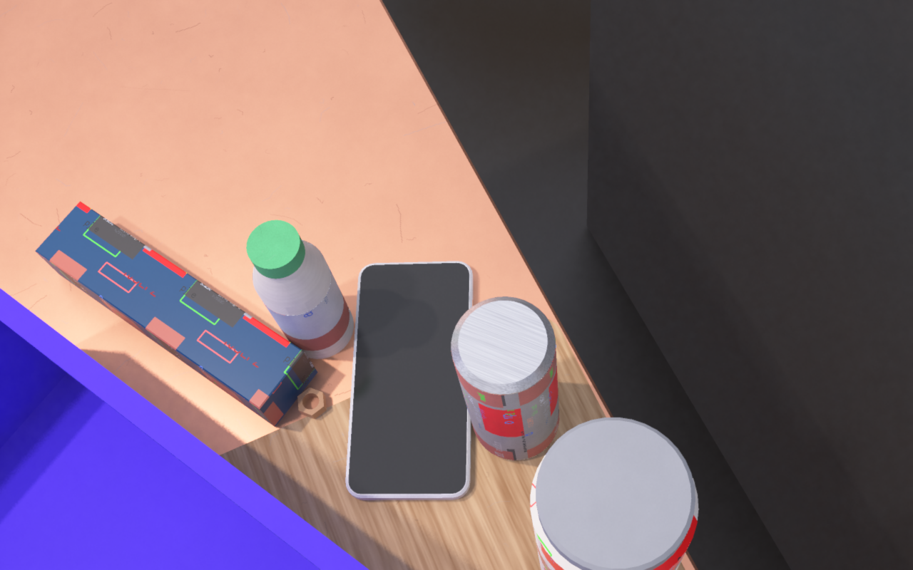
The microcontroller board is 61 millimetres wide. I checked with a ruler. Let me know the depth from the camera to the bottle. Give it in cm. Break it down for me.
True span ~ 4.2 cm
Edges: (267, 308), (329, 268)
Span in pixels = sqrt((329 - 267)**2 + (308 - 268)**2) = 74 px
Focal length ~ 1090 px
Distance = focal length * true span / span in pixels = 1090 * 4.2 / 74 = 61.9 cm
